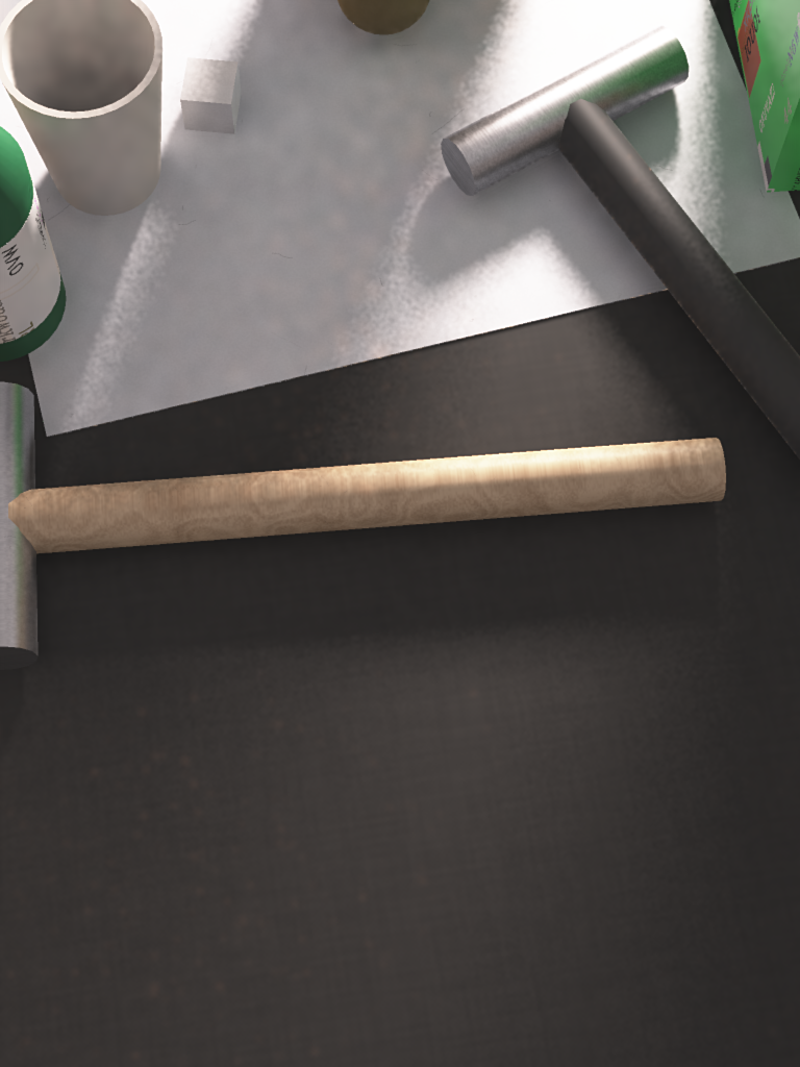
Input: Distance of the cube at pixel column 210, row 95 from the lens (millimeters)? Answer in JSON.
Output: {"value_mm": 787}
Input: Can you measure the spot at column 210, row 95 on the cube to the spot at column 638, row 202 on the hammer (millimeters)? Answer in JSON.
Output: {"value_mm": 186}
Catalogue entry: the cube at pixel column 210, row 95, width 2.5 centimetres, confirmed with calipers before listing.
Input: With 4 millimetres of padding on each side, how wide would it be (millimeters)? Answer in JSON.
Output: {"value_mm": 33}
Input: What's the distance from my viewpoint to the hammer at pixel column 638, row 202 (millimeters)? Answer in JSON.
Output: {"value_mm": 762}
